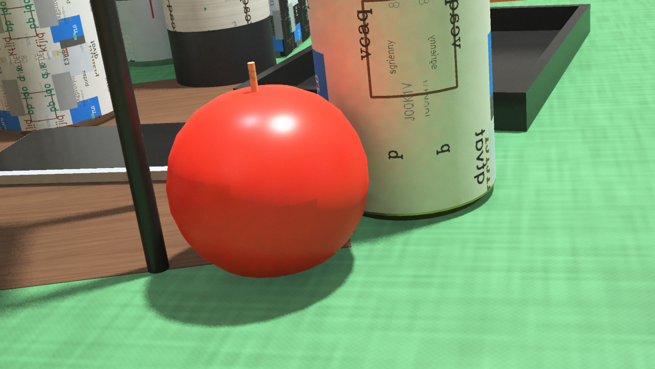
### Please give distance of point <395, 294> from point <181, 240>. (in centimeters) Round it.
10cm

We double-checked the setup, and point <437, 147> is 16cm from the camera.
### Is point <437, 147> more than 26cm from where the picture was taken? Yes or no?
no

